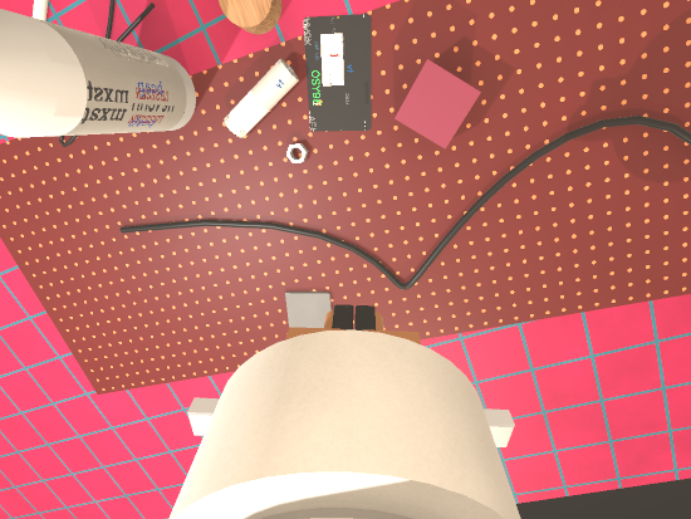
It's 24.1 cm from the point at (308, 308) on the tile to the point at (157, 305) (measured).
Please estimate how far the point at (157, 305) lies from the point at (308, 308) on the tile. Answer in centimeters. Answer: 24.1 cm
